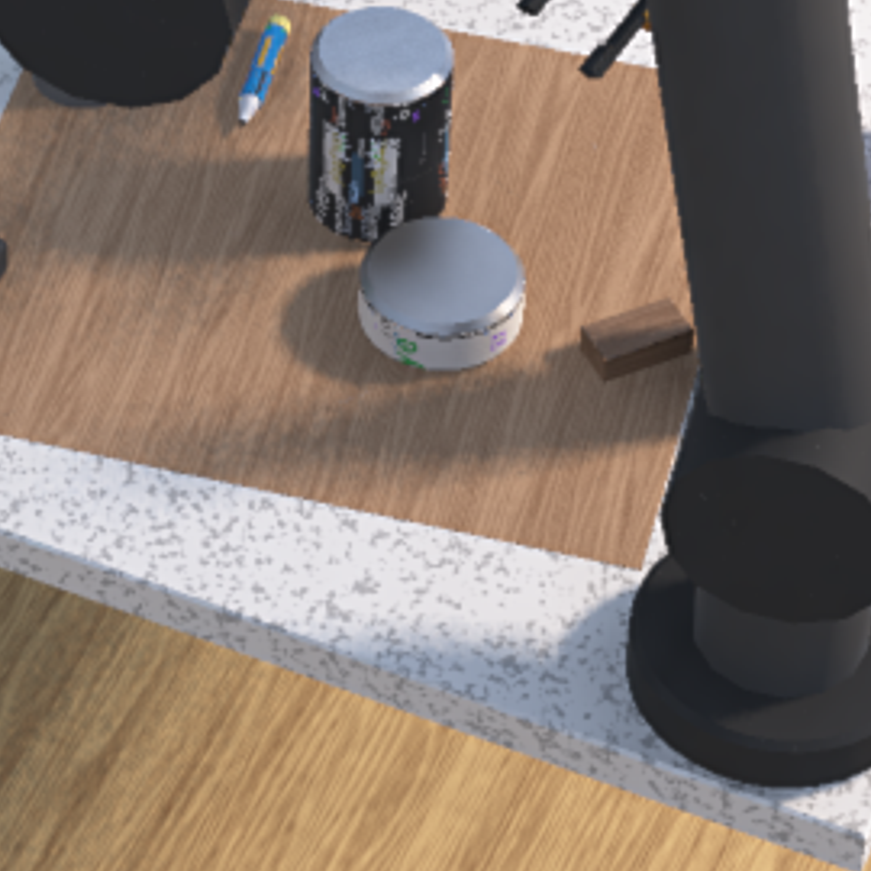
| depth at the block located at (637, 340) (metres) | 2.3 |
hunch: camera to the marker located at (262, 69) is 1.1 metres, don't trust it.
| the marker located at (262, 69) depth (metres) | 2.5 |
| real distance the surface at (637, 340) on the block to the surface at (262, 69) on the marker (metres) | 0.3 |
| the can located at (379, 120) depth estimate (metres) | 2.3 |
